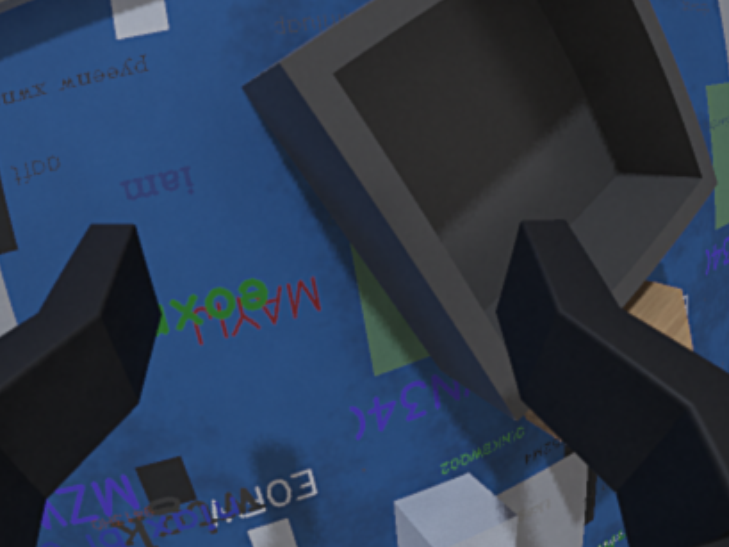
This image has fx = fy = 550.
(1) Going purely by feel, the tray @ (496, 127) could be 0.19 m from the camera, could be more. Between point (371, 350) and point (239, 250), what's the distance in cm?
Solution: 5.3 cm
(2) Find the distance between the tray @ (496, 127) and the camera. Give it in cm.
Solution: 17.1 cm
